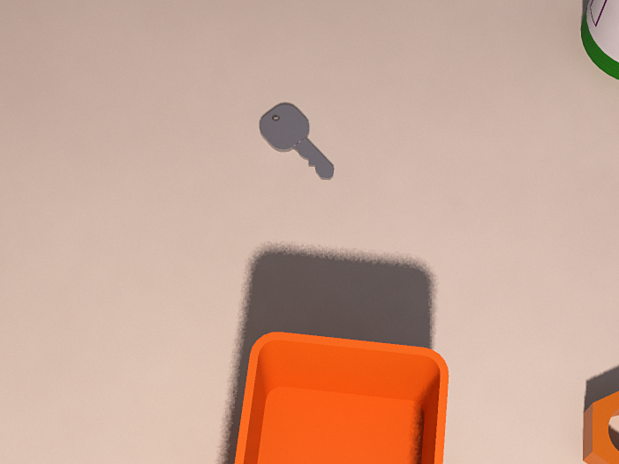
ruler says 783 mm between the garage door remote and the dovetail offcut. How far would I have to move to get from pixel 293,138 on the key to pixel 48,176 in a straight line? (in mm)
127 mm
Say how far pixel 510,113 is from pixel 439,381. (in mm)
188 mm
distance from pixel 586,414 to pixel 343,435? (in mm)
113 mm
